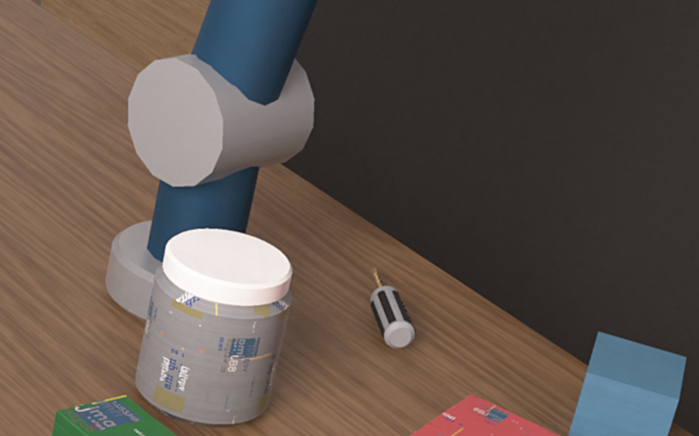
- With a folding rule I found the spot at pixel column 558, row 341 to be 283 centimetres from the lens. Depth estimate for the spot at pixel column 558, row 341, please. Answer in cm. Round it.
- 283 centimetres.
